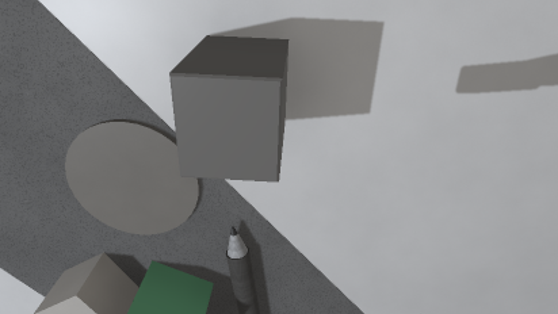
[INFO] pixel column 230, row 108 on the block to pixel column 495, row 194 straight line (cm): 20.4
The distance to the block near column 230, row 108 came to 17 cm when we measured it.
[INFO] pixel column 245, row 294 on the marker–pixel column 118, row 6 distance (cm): 21.8
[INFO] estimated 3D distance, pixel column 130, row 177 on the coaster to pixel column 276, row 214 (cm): 10.6
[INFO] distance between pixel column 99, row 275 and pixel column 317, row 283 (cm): 17.1
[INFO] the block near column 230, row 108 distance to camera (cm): 17
